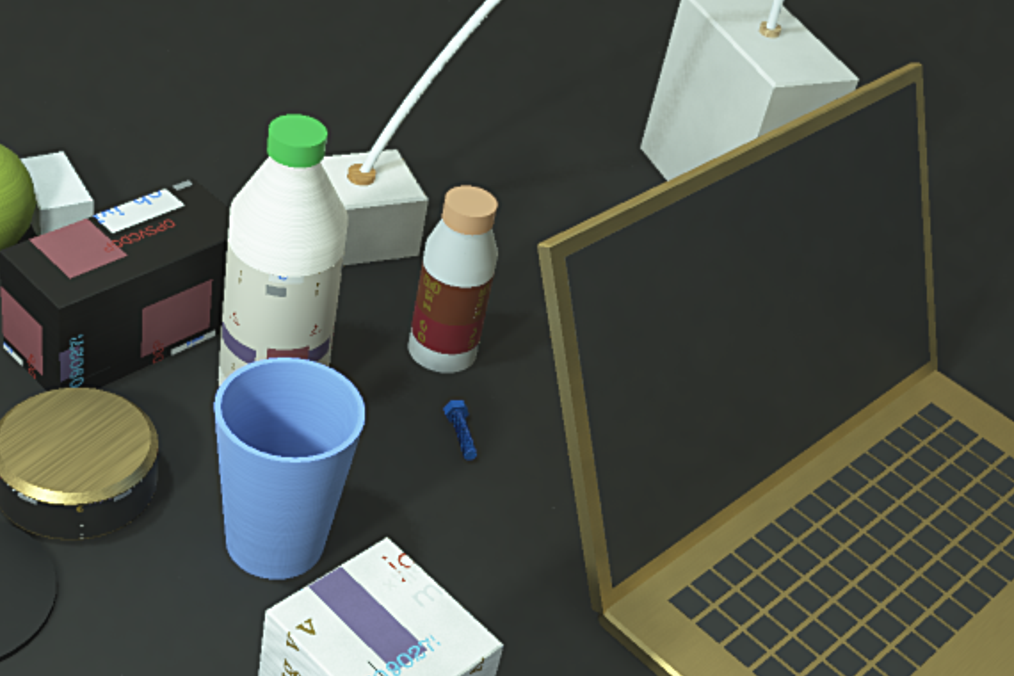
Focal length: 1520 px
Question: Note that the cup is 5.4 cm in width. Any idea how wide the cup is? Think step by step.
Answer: True size ≈ 5.4 cm (as stated)
So the width is 5.4 cm.
